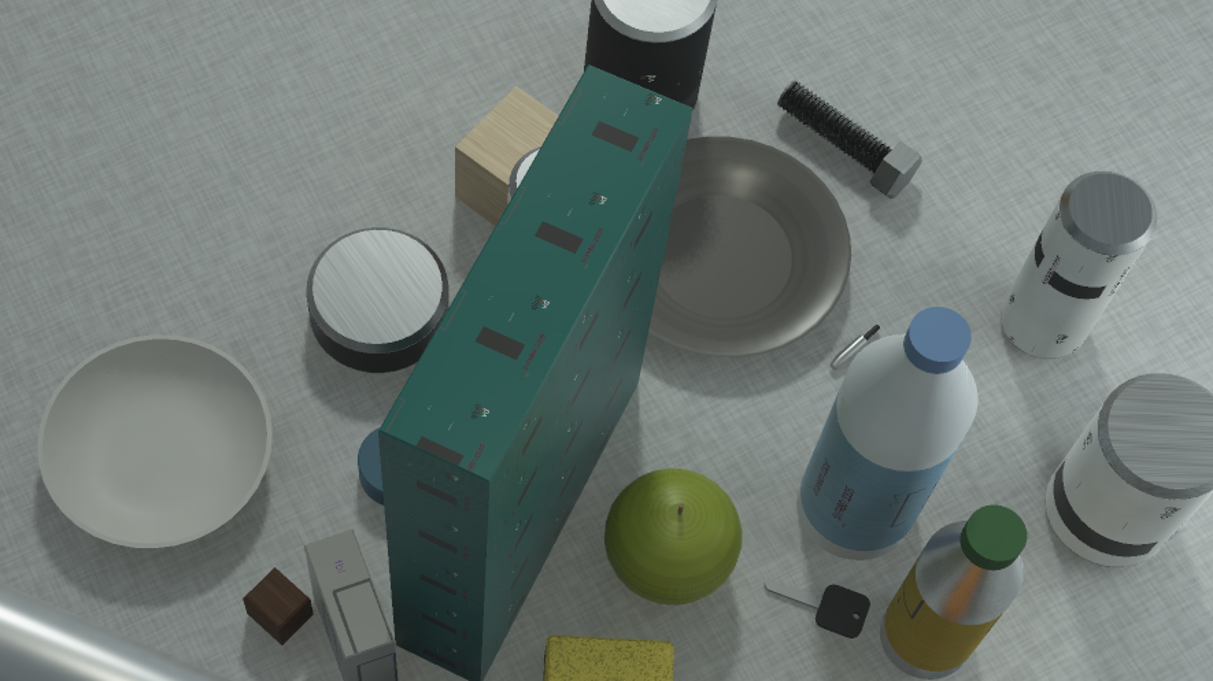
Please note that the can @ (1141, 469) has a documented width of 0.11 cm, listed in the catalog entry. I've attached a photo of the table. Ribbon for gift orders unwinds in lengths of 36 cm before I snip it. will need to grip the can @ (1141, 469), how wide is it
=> That 0.11 cm doesn't fit this picture. I'd estimate 7.4 cm.
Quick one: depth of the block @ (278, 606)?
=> roughly 110.1 cm
